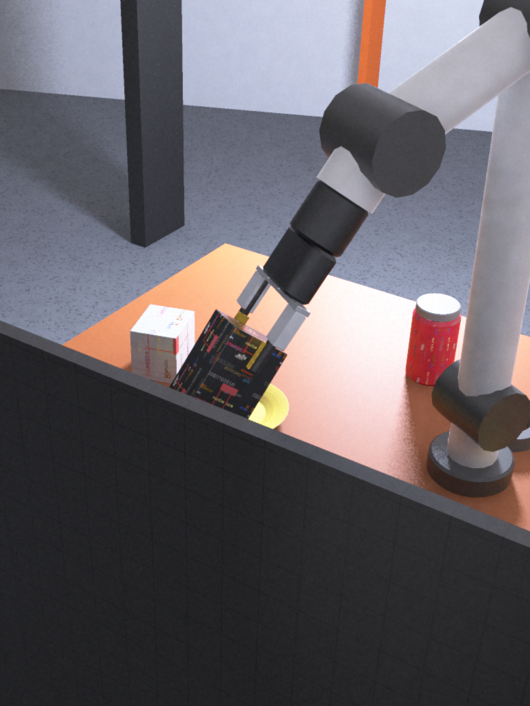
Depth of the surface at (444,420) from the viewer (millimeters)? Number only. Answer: 1502
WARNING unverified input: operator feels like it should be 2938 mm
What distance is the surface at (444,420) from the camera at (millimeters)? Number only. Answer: 1502
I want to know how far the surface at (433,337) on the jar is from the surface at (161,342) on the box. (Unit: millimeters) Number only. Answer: 428
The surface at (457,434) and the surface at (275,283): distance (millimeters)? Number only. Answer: 423
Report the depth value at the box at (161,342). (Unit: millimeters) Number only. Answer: 1528
